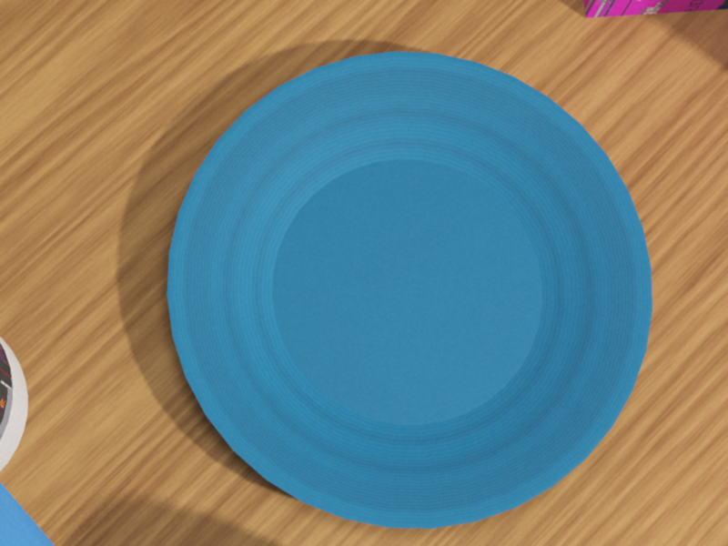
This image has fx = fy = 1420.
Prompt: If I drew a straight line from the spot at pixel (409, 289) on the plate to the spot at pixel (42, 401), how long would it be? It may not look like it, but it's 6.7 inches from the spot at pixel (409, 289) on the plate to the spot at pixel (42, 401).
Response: Straight line: 6.7 inches.

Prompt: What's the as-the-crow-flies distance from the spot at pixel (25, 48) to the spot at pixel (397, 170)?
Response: I get 7.1 inches.

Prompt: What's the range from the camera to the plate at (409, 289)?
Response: That's 25.2 inches.

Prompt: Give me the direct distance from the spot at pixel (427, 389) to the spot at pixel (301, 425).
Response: 2.3 inches

